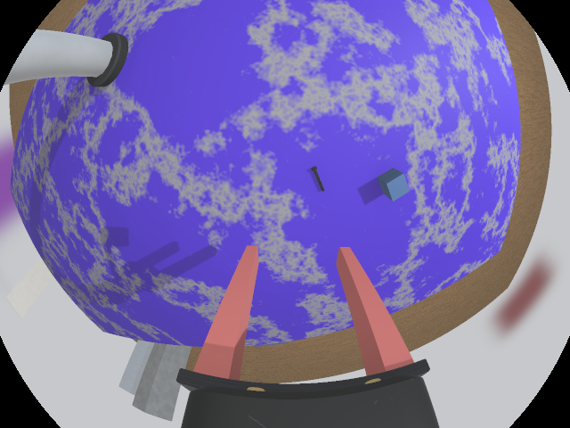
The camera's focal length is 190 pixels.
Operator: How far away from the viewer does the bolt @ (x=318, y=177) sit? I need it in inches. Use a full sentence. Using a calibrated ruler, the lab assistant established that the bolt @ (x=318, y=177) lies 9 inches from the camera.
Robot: The z-distance from the camera to the bolt @ (x=318, y=177) is 9 inches.
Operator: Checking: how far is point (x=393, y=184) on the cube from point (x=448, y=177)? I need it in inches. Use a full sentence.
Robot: Taking depth into account, point (x=393, y=184) on the cube and point (x=448, y=177) are 5.3 inches apart.
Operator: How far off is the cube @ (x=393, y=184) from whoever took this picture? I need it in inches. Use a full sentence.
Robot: The scene depth at the cube @ (x=393, y=184) is 8.2 inches.
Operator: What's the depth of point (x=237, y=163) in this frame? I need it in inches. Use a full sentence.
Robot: The distance between the lens and point (x=237, y=163) is 8.9 inches.
